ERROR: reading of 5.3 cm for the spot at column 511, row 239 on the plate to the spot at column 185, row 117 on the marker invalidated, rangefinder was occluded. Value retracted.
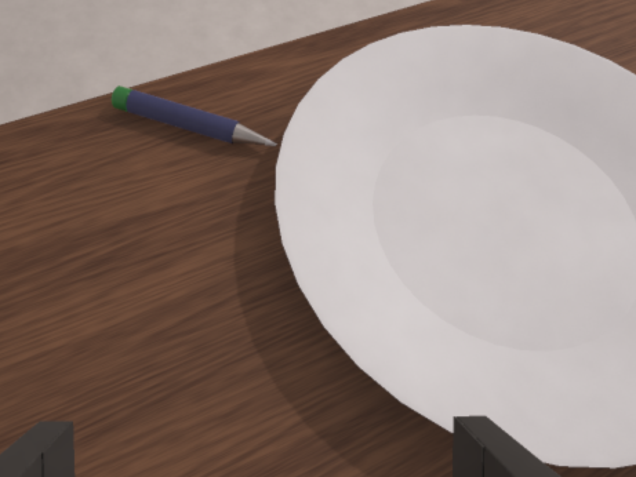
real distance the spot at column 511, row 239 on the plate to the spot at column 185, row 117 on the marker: 18.6 cm
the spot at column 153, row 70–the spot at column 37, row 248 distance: 108.6 cm
